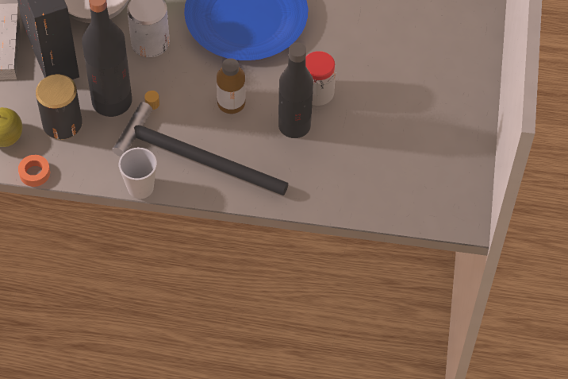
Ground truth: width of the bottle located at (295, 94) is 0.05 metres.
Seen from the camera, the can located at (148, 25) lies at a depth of 2.39 metres.
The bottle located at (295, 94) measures 0.05 metres across.
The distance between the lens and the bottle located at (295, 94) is 2.26 metres.
